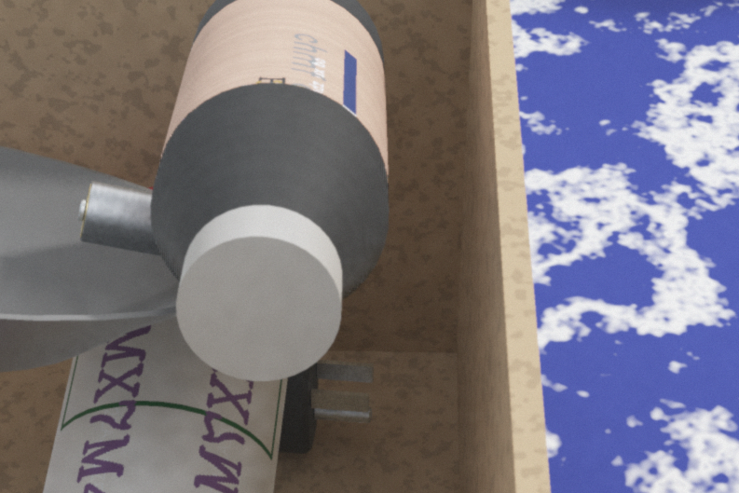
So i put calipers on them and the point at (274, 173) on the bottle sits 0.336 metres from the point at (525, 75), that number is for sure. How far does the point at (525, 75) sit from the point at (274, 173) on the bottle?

0.336 metres

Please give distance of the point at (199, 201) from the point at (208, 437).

0.091 metres

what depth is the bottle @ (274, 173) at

0.287 metres

